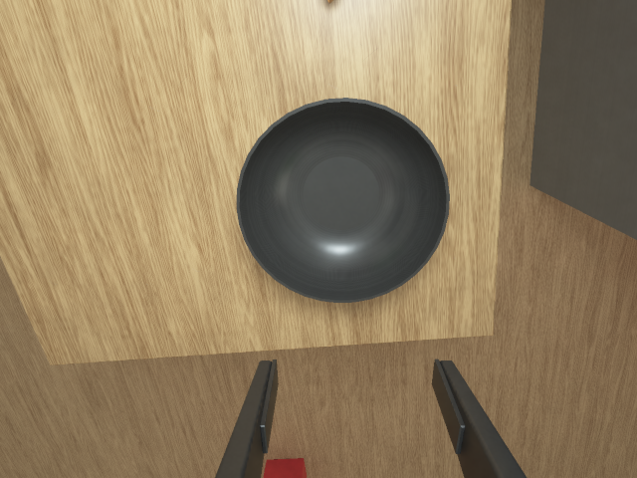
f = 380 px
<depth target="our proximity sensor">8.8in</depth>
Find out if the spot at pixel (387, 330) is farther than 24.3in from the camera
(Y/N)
N
